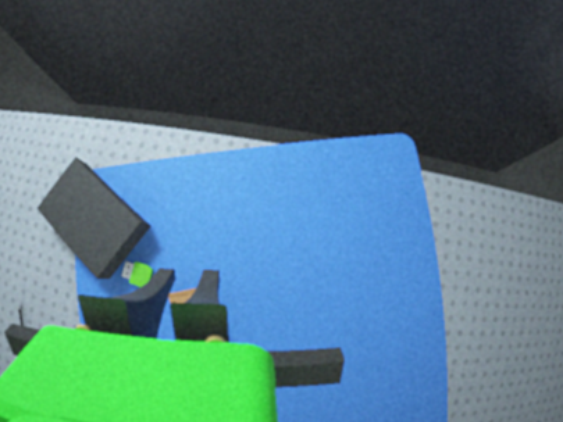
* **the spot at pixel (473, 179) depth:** 108.4 centimetres
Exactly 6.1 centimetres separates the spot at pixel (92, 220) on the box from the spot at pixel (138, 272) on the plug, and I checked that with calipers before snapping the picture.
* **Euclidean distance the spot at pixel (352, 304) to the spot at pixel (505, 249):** 17.8 centimetres
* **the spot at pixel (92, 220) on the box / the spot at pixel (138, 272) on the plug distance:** 6.1 centimetres
